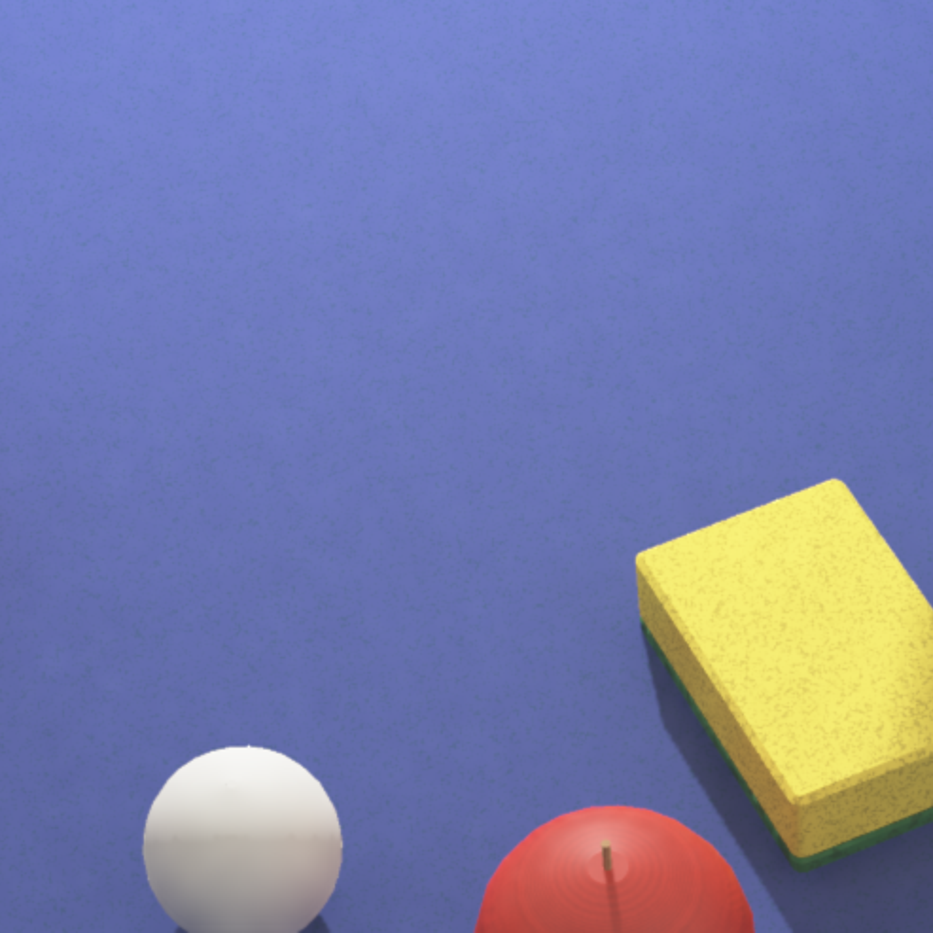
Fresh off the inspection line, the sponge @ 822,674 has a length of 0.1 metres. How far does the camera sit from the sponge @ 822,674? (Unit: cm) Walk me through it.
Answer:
Real size = 10.0 cm (your figure)
Endpoints: (727, 520), (921, 825)
Apparent size = sqrt((921 - 727)^2 + (825 - 520)^2) = 361 px
Focal length: about 4660 px
Depth = focal length * real size / apparent size = 4660 * 10.0 / 361 = 129.1 cm
